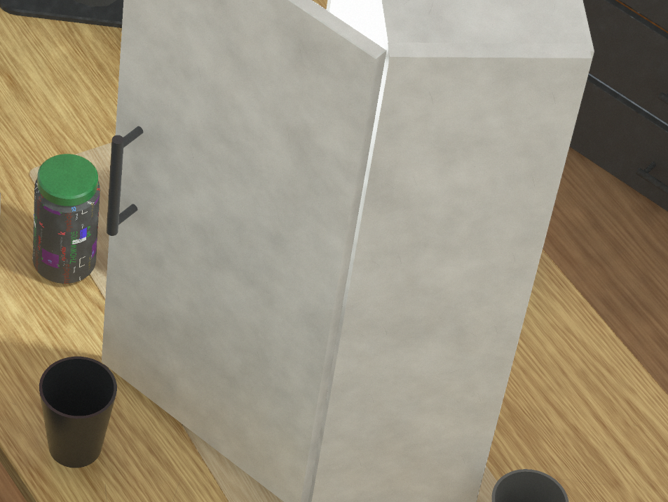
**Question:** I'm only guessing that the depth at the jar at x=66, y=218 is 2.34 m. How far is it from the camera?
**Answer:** Close to 2.58 m.

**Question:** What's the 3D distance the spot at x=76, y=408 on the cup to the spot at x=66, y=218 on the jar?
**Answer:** Looks like 0.2 m.

